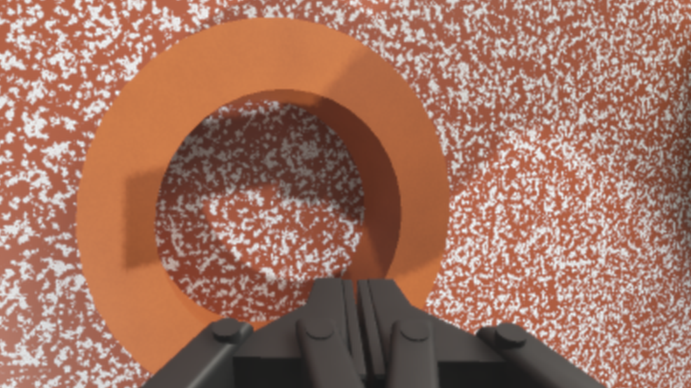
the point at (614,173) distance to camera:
0.227 m
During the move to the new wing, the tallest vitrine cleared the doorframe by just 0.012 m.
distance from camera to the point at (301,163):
0.156 m
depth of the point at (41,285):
0.12 m
